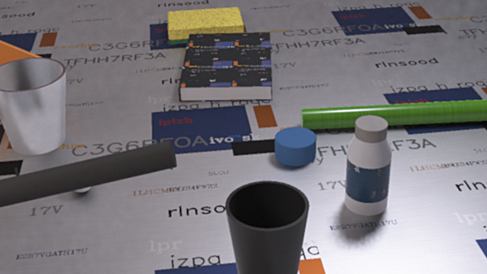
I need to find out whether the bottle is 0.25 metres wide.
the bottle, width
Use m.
About 0.041 metres.

